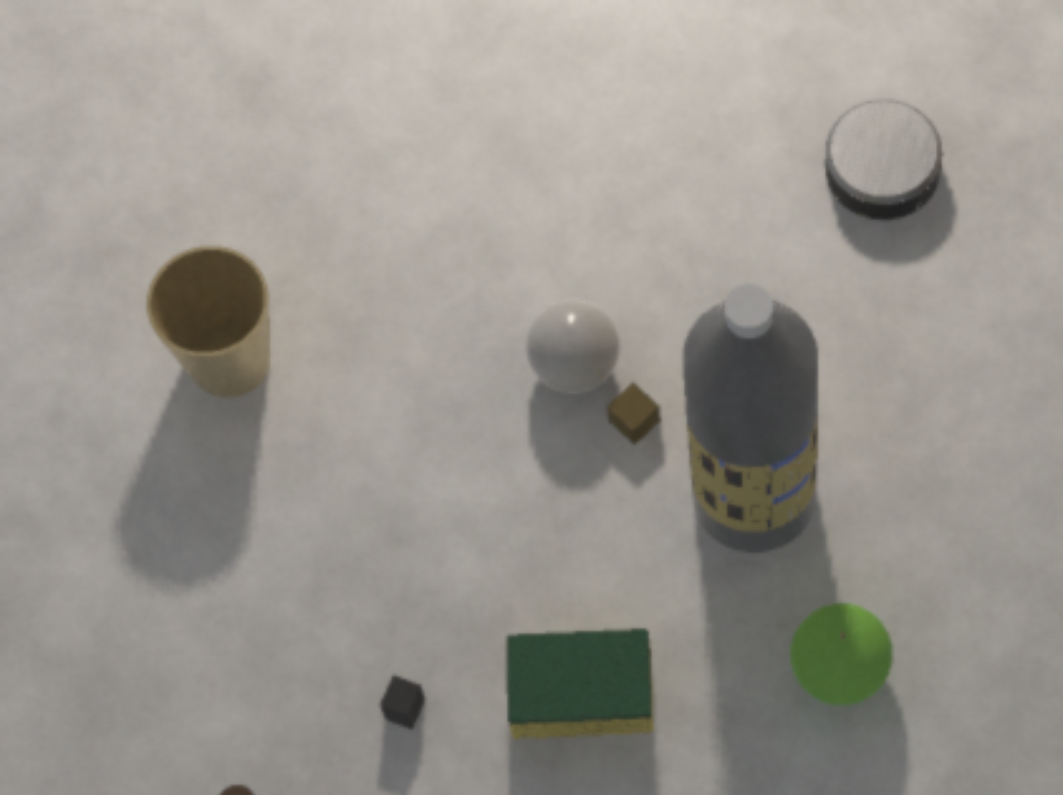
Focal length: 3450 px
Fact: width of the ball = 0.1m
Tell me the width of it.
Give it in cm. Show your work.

Actual size = 10.0 cm, as given
So the width is 10.0 cm.
